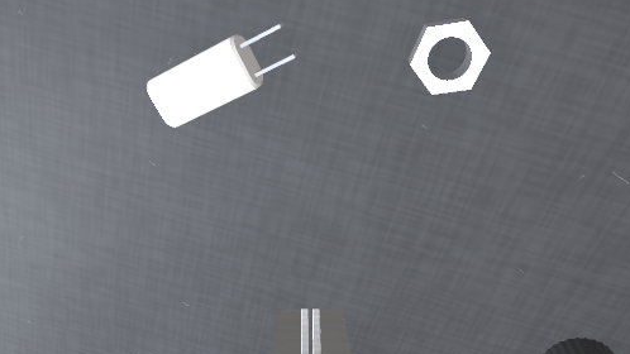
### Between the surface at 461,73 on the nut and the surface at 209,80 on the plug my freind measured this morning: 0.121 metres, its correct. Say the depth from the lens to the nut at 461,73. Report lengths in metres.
0.228 metres

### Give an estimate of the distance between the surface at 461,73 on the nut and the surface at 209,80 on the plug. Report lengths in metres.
0.121 metres

